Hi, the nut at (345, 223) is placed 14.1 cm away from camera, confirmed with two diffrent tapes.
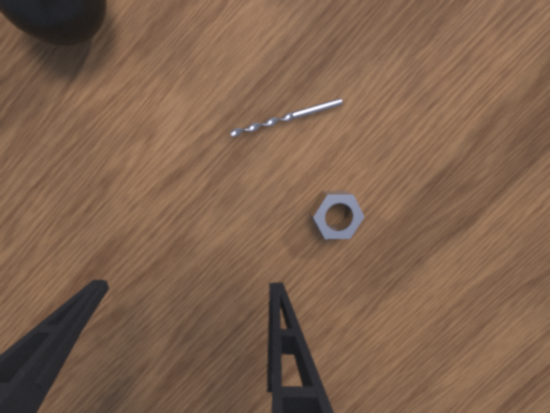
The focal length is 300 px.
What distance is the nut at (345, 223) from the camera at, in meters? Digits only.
0.141
